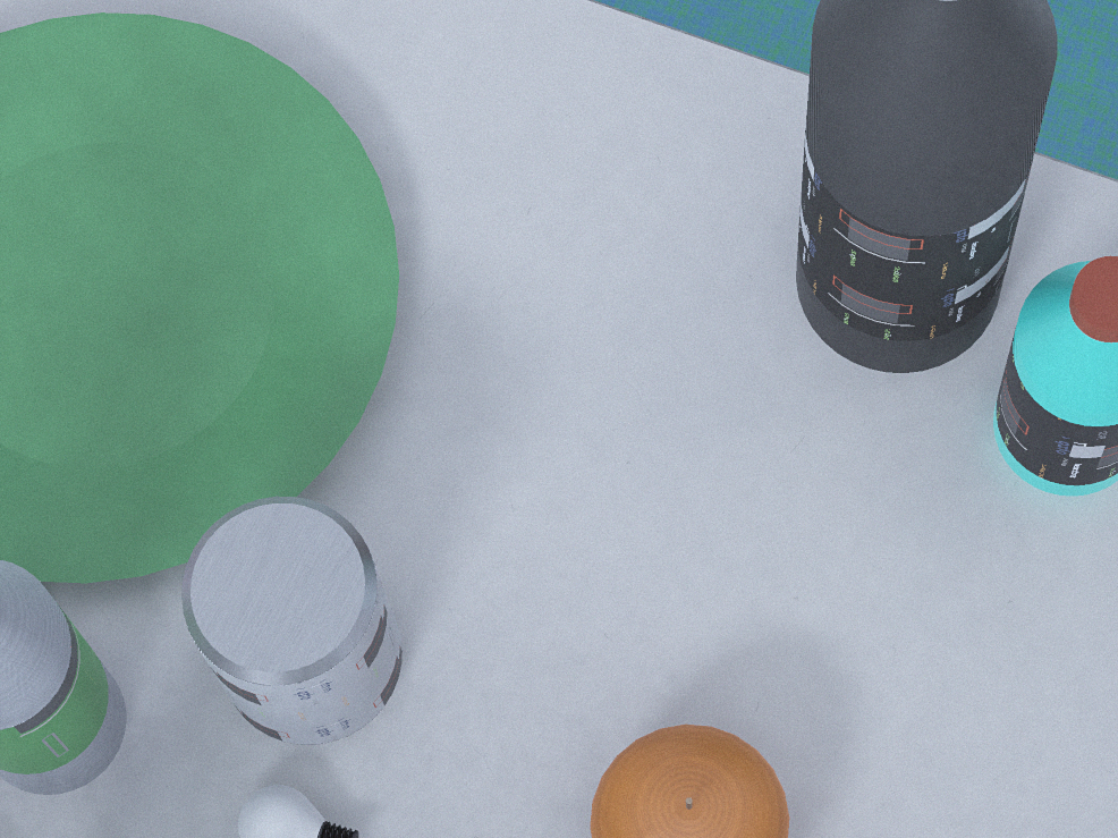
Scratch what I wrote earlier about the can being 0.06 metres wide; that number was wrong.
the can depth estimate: 1.16 metres
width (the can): 0.07 metres
